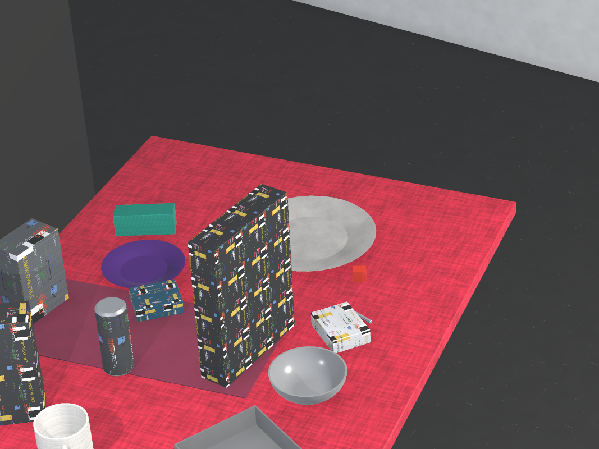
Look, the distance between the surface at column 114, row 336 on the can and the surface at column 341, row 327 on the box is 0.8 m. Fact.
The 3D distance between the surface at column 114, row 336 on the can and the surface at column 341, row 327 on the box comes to 0.8 m.
